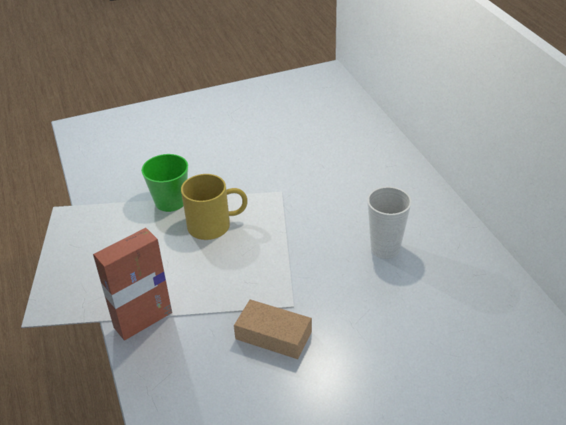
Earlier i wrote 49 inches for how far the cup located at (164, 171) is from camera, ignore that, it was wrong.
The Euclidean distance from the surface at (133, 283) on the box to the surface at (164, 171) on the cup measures 14.1 inches.
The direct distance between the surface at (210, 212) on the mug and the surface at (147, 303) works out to 8.6 inches.
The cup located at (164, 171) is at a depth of 55.8 inches.
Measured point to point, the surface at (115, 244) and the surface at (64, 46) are 102.4 inches apart.
